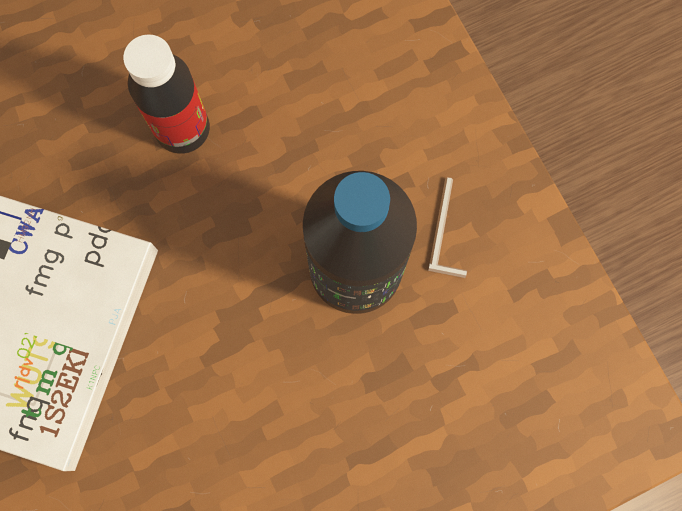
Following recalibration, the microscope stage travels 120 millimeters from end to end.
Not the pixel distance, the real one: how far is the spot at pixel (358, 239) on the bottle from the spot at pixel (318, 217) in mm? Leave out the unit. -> 31
